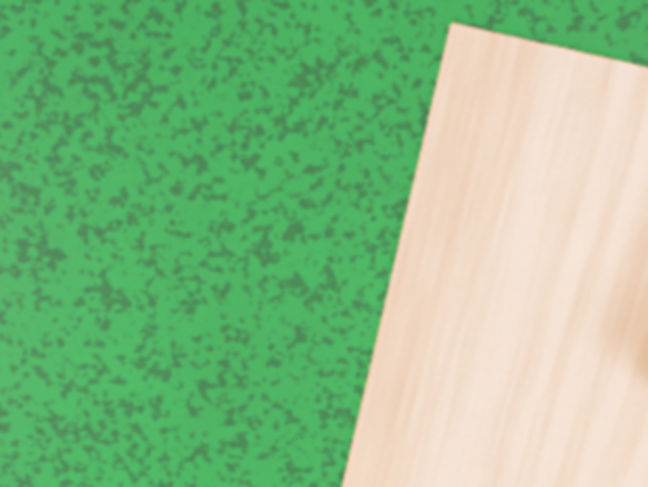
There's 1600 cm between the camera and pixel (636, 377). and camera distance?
1600 cm can't be right. It looks like about 41.7 cm.
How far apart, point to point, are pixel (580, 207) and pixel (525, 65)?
5.8 cm
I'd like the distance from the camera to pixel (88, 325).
42.8 cm
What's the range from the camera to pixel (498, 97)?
38.2 cm
